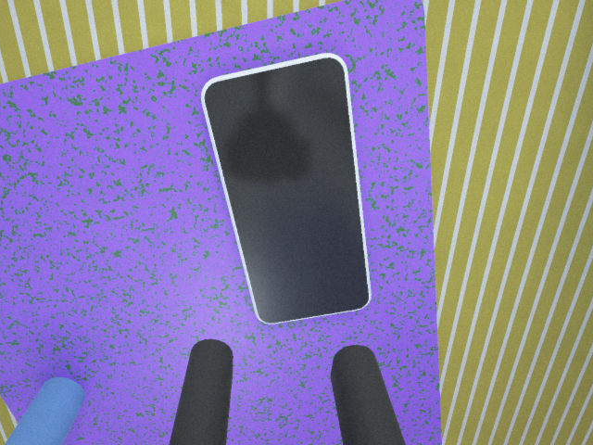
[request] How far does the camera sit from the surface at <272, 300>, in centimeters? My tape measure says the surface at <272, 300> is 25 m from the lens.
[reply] I think there's been a mix-up: it looks like 25 centimeters, not 25 m.
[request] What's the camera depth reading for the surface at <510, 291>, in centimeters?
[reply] 27.2 centimeters
